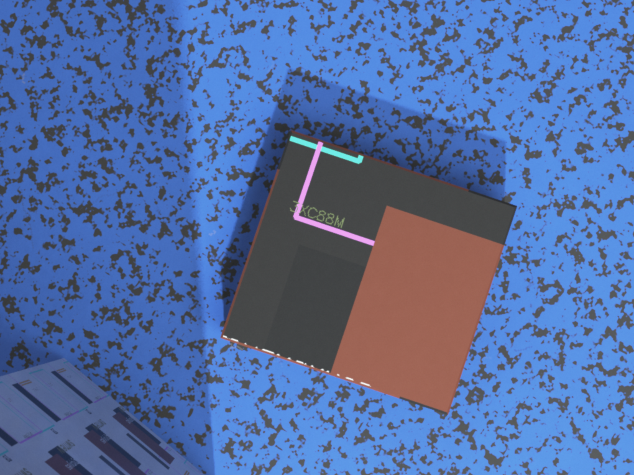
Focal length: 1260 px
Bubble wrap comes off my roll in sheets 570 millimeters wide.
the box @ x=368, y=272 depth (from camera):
419 millimeters.
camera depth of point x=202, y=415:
444 millimeters.
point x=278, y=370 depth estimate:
445 millimeters.
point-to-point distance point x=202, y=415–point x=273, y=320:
51 millimeters.
